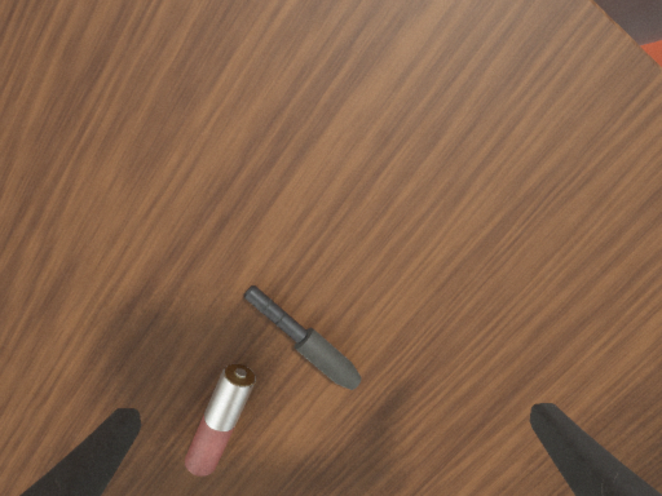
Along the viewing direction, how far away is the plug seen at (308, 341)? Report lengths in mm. ~155 mm
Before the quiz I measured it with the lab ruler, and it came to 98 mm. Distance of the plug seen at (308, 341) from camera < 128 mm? yes
